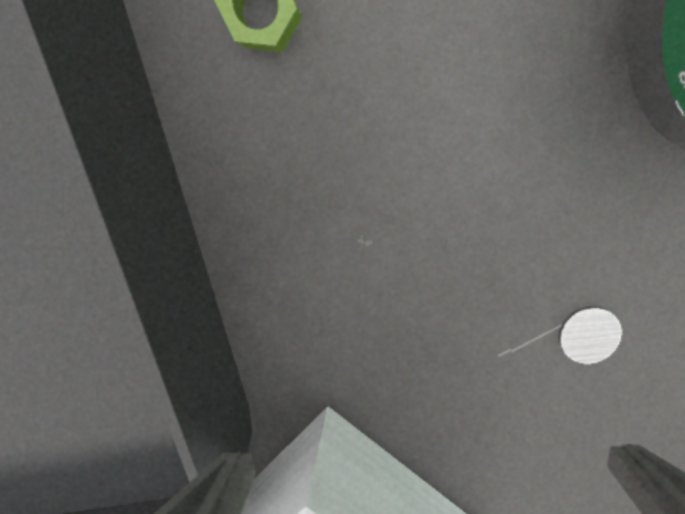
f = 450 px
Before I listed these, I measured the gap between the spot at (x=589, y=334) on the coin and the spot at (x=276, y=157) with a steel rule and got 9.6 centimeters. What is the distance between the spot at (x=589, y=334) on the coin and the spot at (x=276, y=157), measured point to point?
9.6 centimeters

